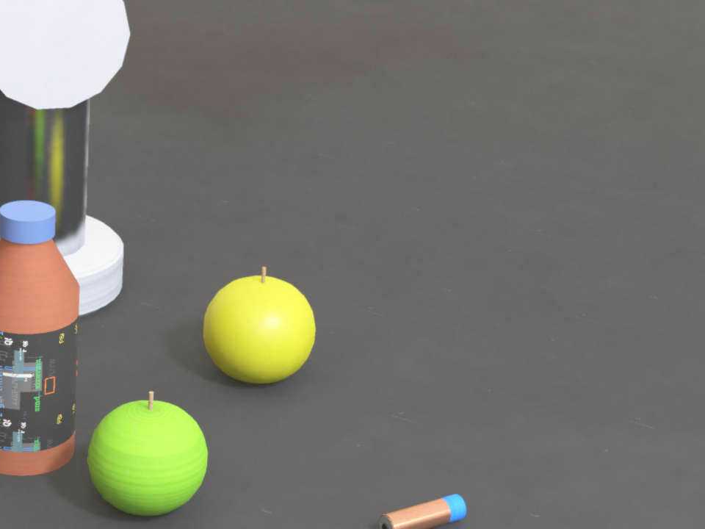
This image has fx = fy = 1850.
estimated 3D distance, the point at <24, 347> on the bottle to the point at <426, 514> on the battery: 23.7 centimetres
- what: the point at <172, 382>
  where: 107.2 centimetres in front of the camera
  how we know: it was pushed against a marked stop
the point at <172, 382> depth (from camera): 107.2 centimetres
